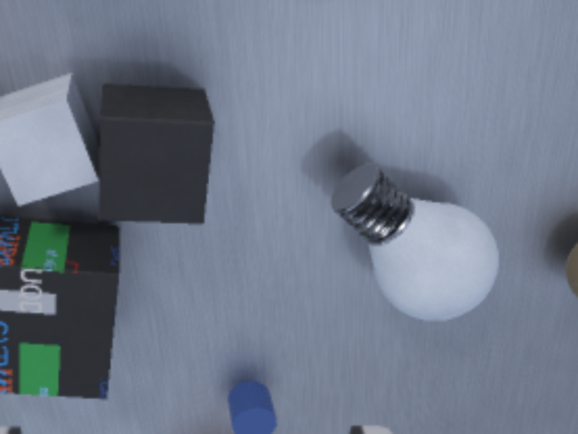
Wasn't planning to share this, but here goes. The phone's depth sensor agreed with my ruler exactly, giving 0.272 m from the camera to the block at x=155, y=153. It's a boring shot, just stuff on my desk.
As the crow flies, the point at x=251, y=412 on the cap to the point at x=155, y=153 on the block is 0.154 m.
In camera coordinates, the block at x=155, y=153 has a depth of 0.272 m.
